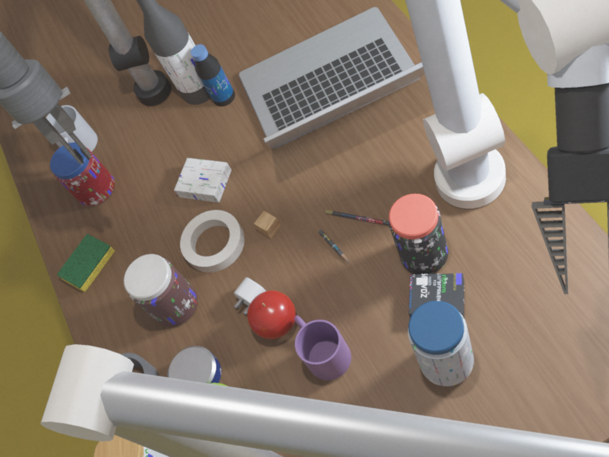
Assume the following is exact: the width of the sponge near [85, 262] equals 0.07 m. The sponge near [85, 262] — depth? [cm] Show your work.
Physical size = 7.0 cm (given)
Endpoints: (72, 252), (99, 272)
Apparent size = √((99 − 72)² + (272 − 252)²) = 34 px
Focal length ≈ 780 px
Distance from the camera = focal length × physical size / apparent size = 780 × 7.0 / 34 = 160.6 cm
